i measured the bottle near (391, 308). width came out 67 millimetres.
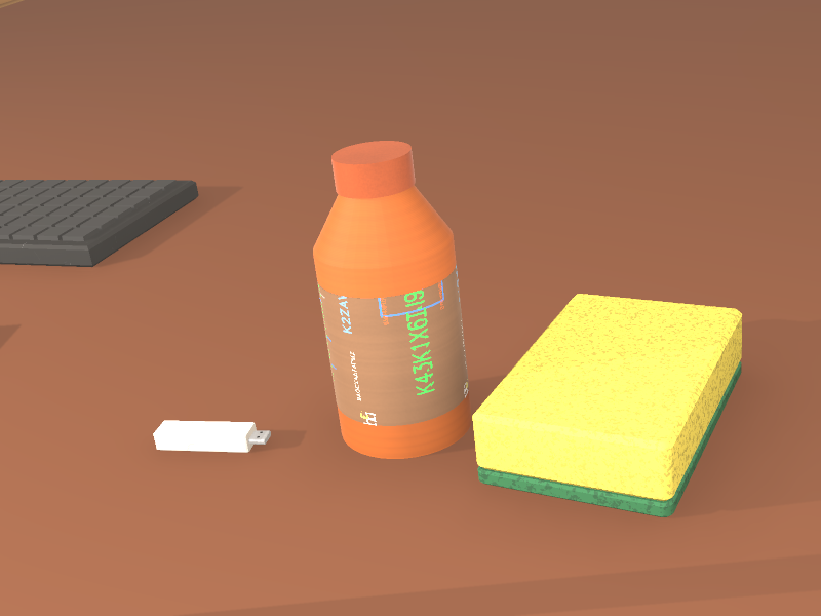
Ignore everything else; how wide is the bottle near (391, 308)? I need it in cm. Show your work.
Real size ≈ 6.7 cm (given)
So the width is 6.7 cm.
